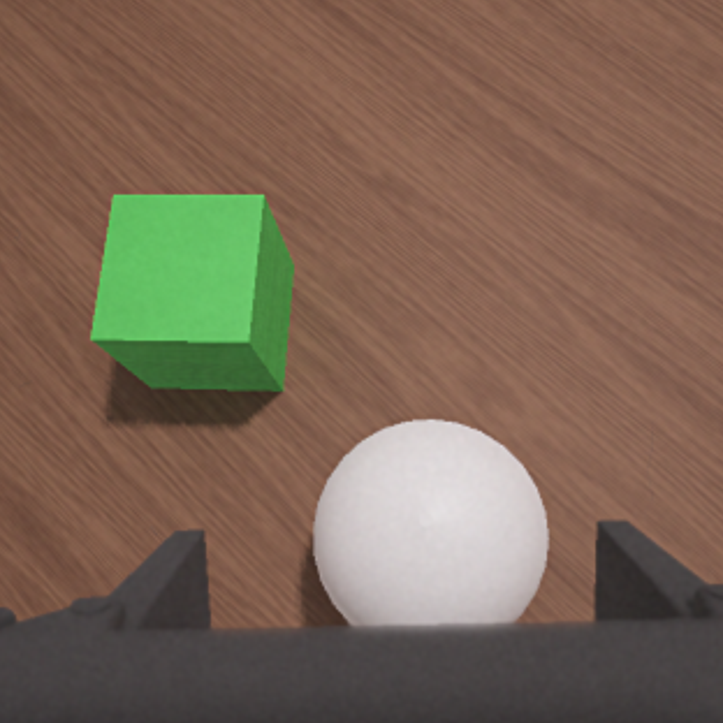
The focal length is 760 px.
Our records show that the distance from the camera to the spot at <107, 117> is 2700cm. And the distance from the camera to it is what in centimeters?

About 32cm, going by the photo. Is 2700cm a typo?

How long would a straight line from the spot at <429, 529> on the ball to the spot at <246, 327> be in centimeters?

approximately 8.4cm

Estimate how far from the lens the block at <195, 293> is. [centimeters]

approximately 23.3cm

